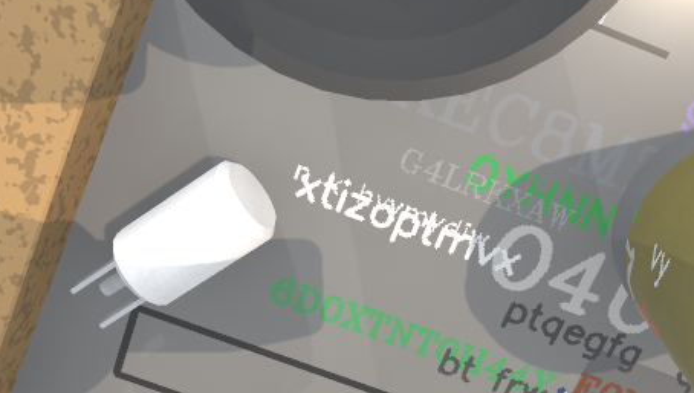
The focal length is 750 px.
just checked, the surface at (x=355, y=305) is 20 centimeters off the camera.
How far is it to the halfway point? It works out to 10 centimeters.
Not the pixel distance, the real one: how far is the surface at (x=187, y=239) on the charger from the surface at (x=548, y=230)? 9 centimeters
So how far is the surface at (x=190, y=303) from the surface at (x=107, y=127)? I get 5.1 centimeters.
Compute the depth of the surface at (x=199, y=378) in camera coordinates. The camera is 21 centimeters from the surface at (x=199, y=378).
